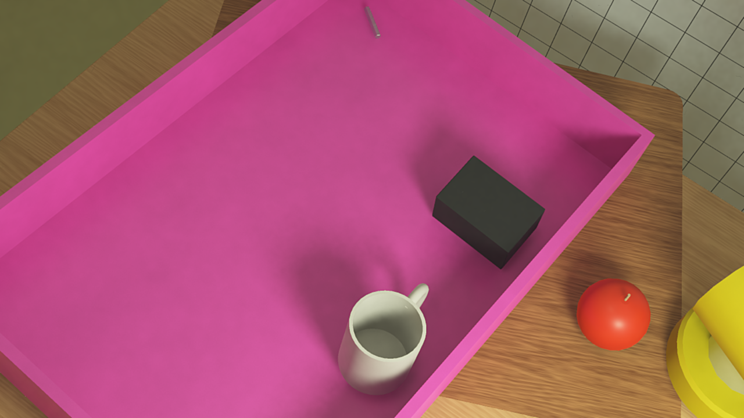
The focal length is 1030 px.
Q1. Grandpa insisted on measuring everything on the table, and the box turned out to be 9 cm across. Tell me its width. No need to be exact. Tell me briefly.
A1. 9 cm wide.

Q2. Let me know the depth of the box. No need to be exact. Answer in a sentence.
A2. The depth is 97 cm.

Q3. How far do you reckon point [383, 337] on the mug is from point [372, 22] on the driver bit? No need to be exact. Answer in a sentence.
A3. I get 37 cm.

